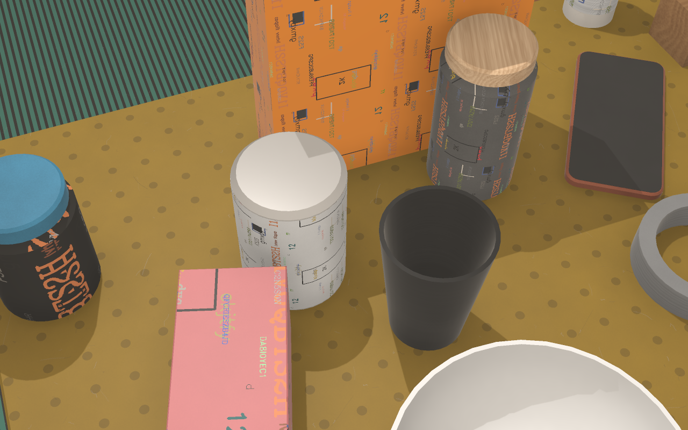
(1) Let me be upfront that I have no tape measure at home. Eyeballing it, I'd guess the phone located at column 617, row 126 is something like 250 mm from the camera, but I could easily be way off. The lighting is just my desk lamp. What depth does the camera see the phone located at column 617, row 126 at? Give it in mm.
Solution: 721 mm
